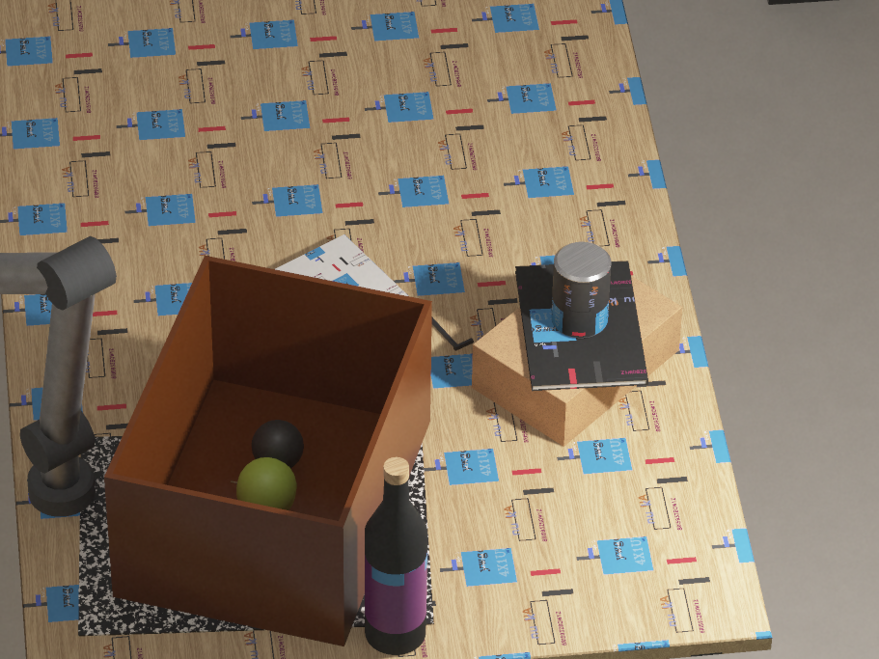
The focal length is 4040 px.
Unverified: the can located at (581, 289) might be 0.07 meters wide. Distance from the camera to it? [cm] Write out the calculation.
True size: about 7.2 cm
Opposite edges: (553, 288), (609, 291)
Apparent size = sqrt((609 - 553)^2 + (291 - 288)^2) = 56 px
Depth = focal length * true size / apparent size = 4040 * 7.2 / 56 = 519.4 cm
